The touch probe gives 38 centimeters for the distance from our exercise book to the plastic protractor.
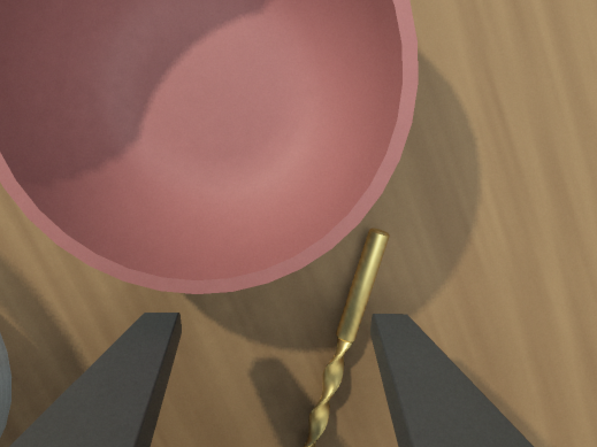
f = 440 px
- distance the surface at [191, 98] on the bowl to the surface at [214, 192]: 2.4 centimeters
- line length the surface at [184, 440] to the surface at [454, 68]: 12.8 centimeters
